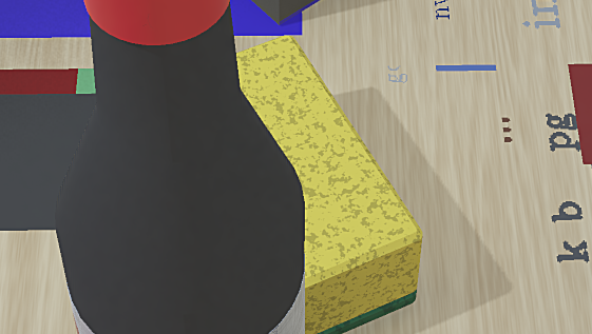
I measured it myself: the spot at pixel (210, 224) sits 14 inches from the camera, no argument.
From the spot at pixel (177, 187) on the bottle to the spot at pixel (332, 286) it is 6 inches.
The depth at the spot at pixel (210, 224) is 14 inches.
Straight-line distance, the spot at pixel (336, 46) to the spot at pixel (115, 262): 10 inches.
